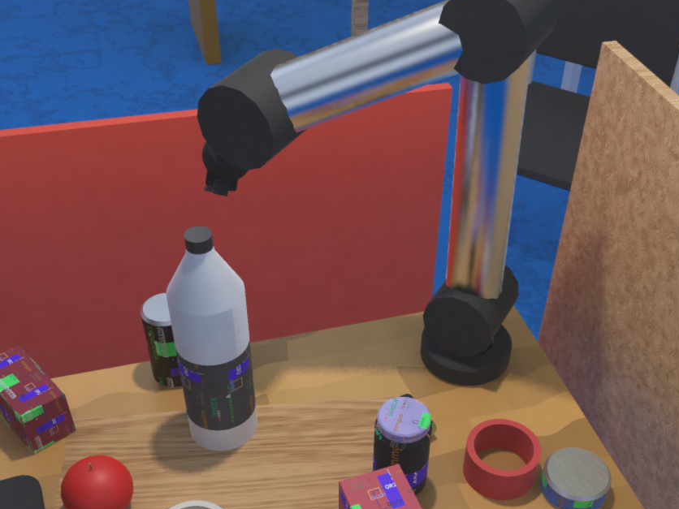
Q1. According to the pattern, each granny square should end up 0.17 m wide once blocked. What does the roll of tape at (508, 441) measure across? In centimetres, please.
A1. 9

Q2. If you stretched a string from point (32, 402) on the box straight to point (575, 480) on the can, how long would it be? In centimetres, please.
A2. 67.8

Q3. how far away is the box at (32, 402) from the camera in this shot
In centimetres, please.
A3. 106.2

